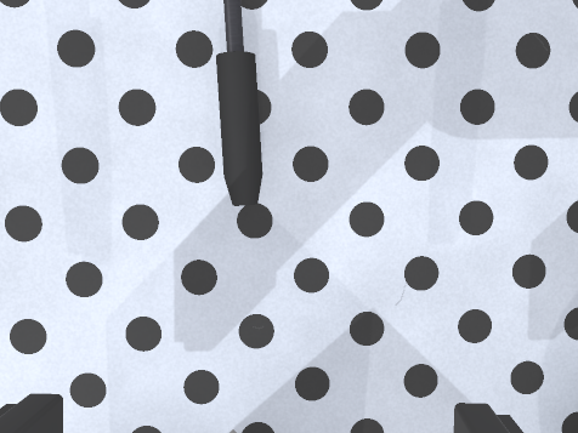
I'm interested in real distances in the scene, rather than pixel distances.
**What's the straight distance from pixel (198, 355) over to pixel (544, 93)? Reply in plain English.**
That's roughly 10.9 cm.

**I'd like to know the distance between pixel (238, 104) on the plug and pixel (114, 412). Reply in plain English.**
Roughly 8.3 cm in a straight line.

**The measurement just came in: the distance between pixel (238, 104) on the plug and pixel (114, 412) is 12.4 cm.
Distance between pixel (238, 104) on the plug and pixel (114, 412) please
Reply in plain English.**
From what you told me, 12.4 cm.

